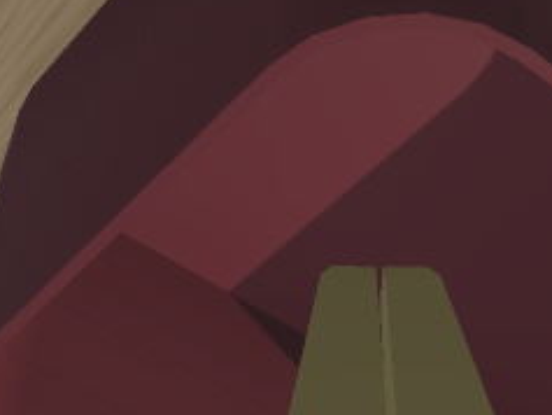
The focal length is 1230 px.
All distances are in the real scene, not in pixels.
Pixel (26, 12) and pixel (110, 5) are 0.021m apart.
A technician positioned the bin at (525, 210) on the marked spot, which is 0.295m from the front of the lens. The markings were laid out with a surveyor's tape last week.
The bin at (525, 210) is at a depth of 0.295m.
